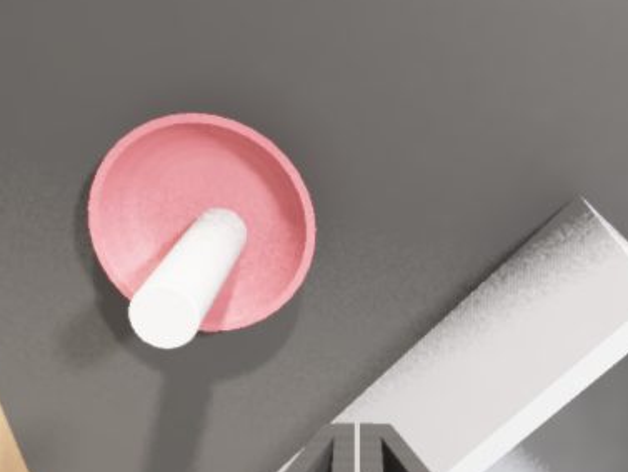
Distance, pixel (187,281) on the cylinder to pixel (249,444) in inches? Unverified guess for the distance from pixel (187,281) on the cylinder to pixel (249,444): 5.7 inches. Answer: 4.9
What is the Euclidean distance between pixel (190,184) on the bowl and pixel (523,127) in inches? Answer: 4.8
